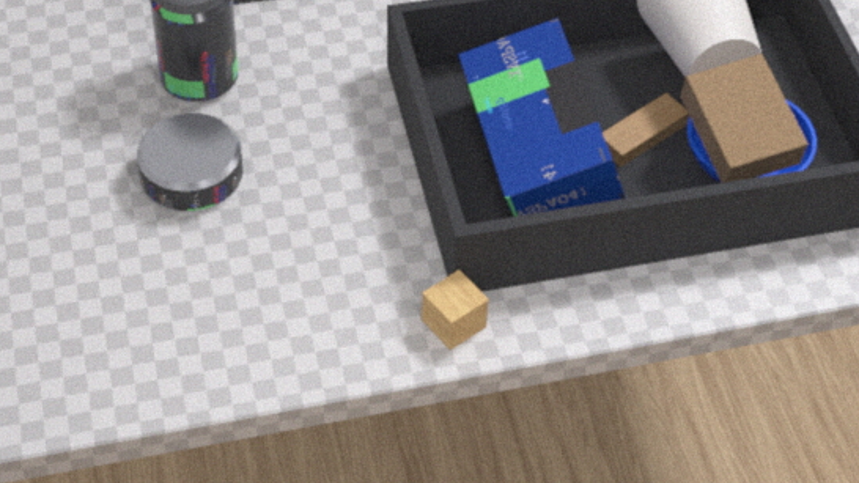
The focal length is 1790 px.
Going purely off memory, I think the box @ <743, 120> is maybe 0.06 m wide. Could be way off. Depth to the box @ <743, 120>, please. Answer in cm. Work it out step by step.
Physical span ≈ 7.6 cm
Edges: (702, 139), (785, 100)
Apparent span = √((785 - 702)² + (139 - 100)²) = 92 px
Depth = focal length × physical span / apparent span = 1790 × 7.6 / 92 = 147.9 cm
